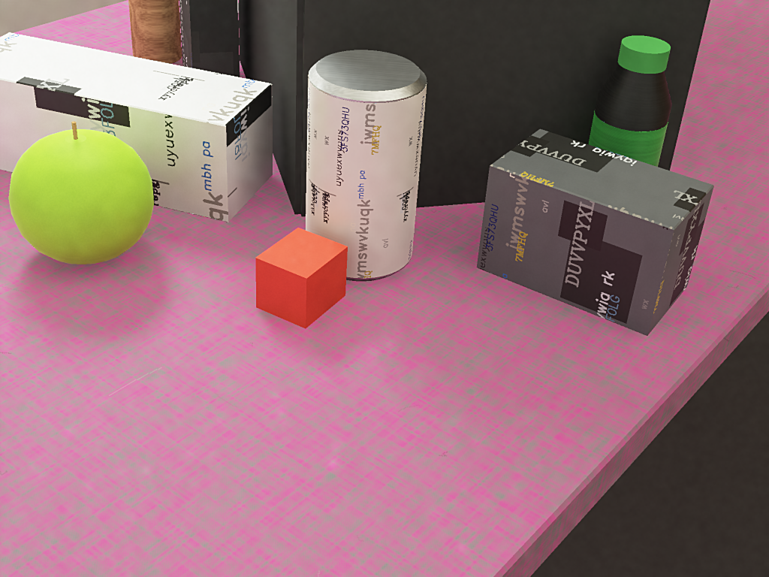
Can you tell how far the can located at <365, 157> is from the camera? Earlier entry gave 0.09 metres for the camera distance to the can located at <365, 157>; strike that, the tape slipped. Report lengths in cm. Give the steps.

True size: about 13.3 cm
Opposite edges: (355, 280), (369, 50)
Size in the image = sqrt((369 - 355)^2 + (280 - 50)^2) = 230 px
Focal length: about 1040 px
Depth = focal length * true size / size in the image = 1040 * 13.3 / 230 = 60.1 cm
